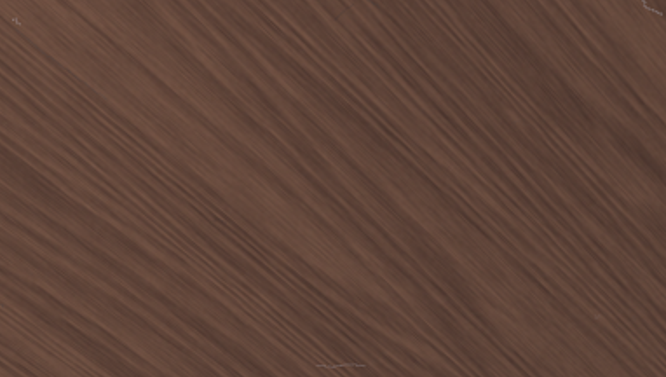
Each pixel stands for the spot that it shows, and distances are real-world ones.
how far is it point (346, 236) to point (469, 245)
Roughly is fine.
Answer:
approximately 0.03 m
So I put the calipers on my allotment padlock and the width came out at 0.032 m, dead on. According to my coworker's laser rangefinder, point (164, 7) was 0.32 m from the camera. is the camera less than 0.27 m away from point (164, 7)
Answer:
no
